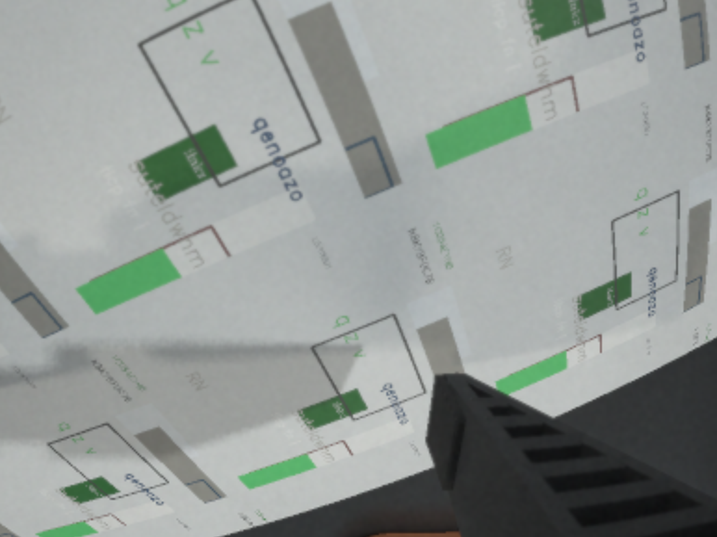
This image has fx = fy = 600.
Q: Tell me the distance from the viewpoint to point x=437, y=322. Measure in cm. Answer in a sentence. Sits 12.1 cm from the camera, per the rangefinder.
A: Point x=437, y=322 has a depth from the camera of 12.1 cm.
